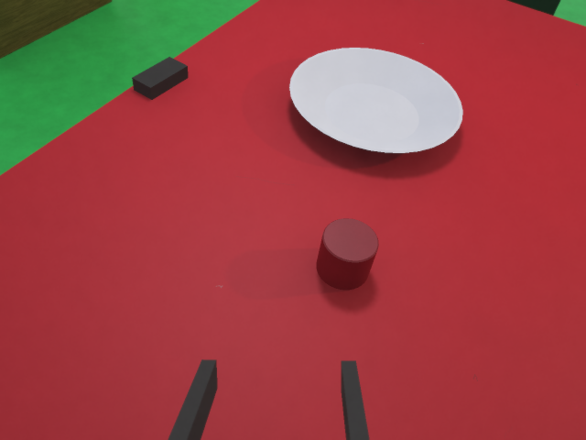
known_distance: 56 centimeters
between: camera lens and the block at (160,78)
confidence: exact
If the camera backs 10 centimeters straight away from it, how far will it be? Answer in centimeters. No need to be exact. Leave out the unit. 66
